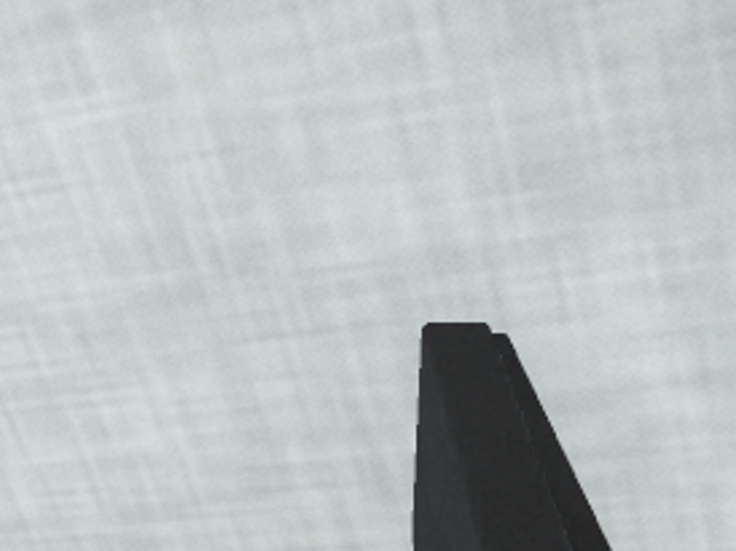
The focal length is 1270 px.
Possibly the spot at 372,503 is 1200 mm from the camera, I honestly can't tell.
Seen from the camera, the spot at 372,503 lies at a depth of 247 mm.
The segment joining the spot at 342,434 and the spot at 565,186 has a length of 65 mm.
